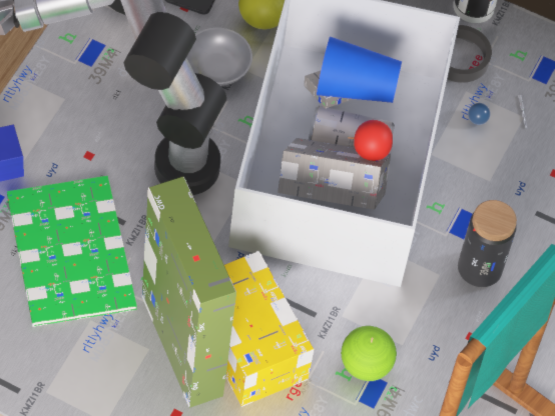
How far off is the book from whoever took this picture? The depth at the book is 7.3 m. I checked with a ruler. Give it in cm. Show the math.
Distance = 730.0 cm (your figure)
Answer: 730.0 cm
